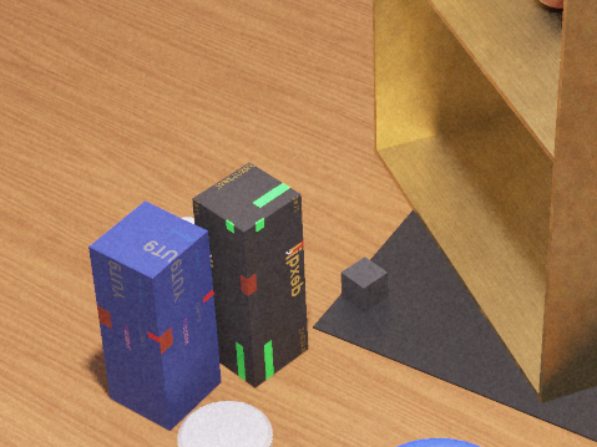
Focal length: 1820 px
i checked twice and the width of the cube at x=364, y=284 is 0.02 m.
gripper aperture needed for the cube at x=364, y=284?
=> 0.02 m
